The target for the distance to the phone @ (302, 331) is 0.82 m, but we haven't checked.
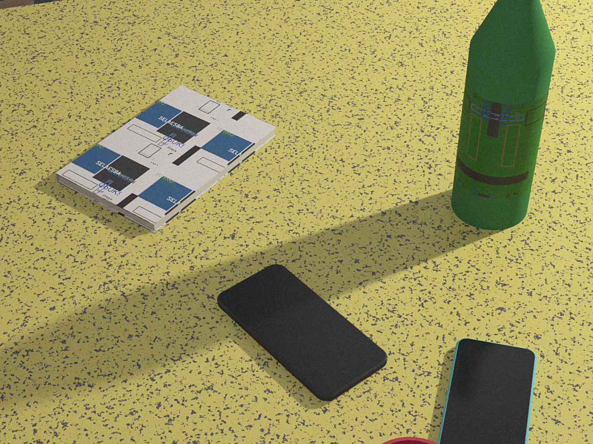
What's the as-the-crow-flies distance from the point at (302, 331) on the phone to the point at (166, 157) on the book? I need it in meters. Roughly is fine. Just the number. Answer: 0.28
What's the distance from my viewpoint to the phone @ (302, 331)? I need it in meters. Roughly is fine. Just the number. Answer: 0.98
